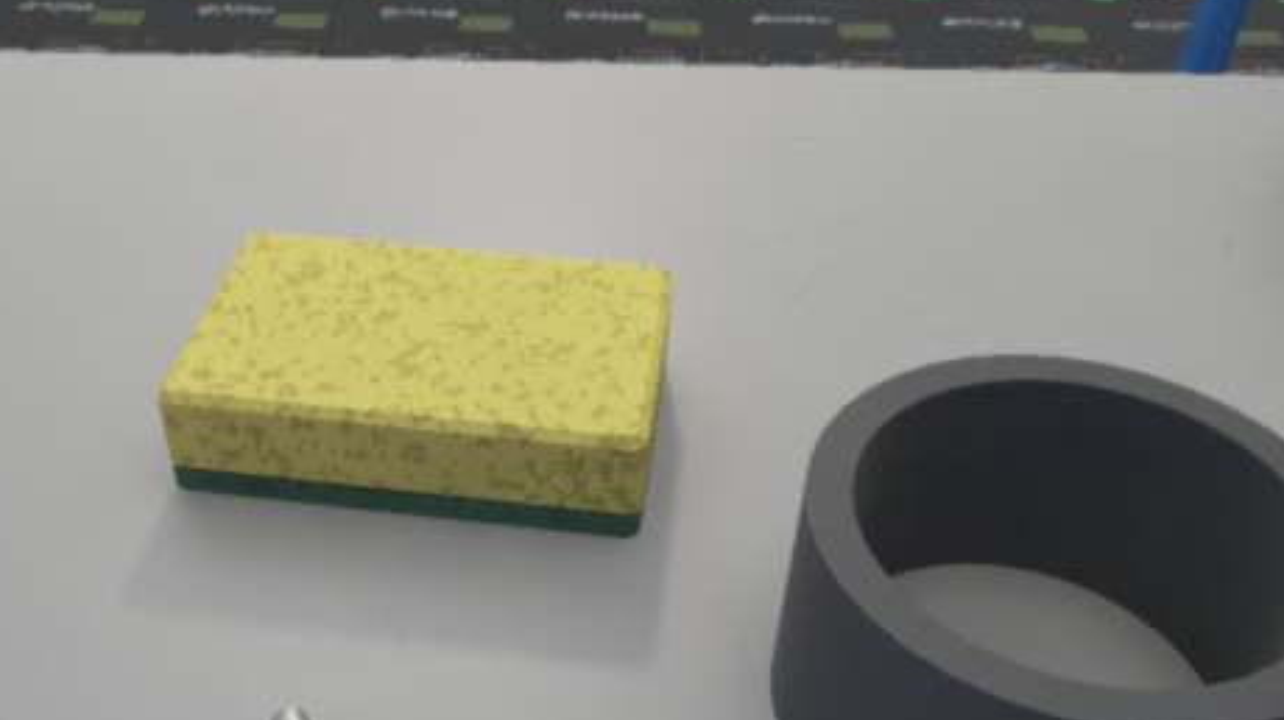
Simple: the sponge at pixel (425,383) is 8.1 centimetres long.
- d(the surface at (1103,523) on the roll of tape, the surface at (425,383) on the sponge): 10.9 centimetres
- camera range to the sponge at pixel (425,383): 23.2 centimetres
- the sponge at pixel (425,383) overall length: 8.1 centimetres
